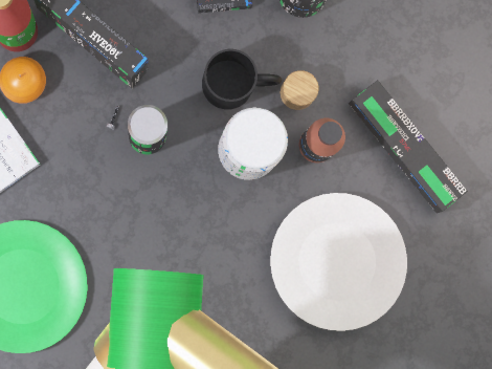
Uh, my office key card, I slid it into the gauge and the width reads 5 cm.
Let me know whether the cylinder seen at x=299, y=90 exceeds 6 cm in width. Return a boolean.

False

